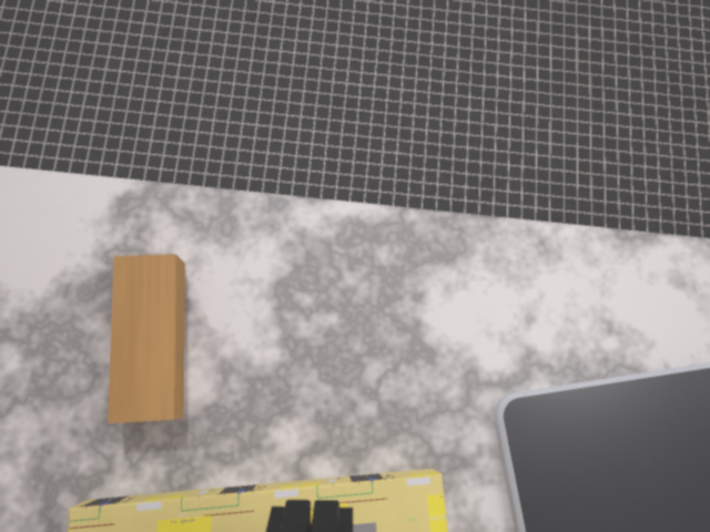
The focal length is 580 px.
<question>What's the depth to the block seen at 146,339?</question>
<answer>23.5 cm.</answer>
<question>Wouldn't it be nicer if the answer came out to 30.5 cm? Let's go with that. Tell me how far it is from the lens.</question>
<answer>23.5 cm.</answer>
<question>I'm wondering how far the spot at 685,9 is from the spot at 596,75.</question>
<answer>29.1 cm.</answer>
